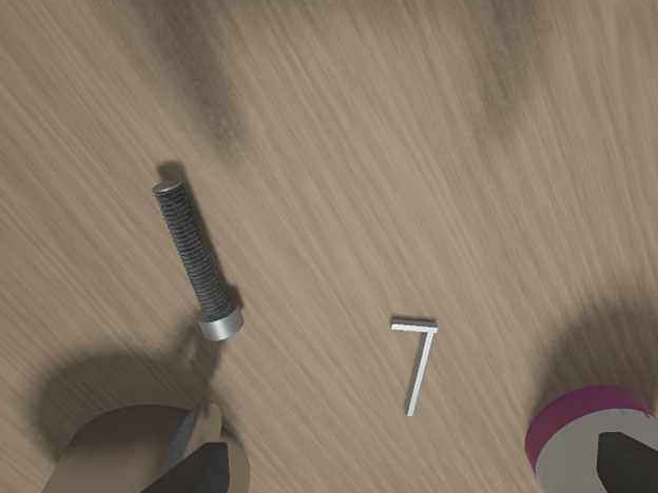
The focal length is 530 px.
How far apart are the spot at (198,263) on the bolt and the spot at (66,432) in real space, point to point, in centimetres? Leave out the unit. 11
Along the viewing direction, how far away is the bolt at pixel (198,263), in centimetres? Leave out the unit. 18.5
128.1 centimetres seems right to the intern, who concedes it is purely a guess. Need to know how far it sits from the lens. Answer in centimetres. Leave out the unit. 18.5
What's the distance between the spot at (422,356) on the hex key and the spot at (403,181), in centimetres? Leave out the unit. 7.5
